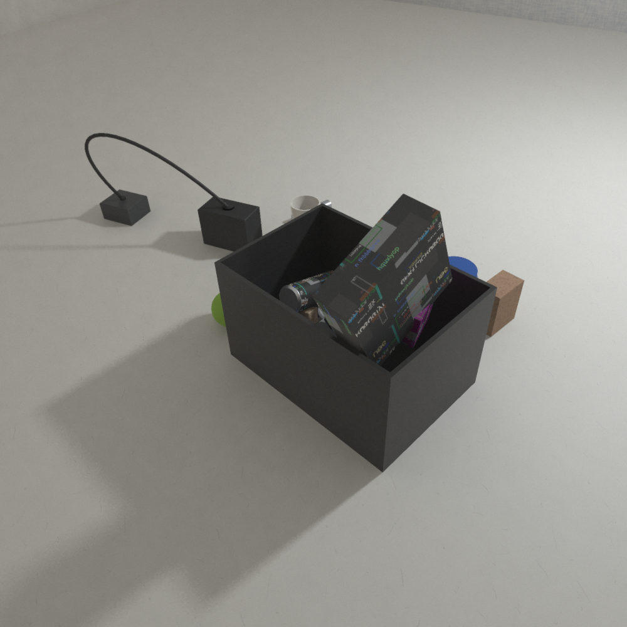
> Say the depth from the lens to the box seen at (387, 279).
28.8 inches
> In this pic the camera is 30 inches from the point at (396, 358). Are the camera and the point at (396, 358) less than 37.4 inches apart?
Yes
